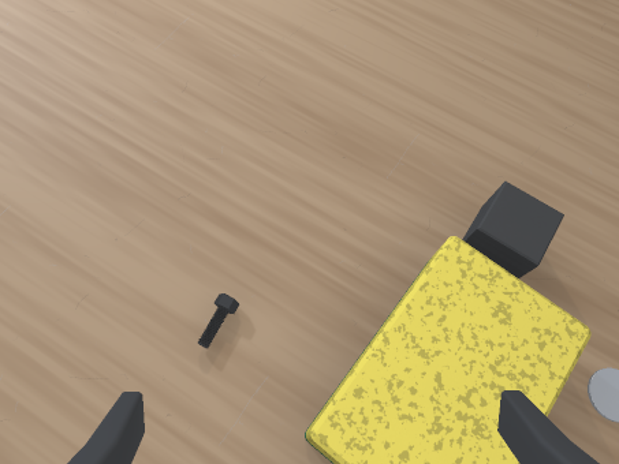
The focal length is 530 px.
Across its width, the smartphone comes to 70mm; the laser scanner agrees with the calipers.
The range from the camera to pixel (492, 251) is 246mm.
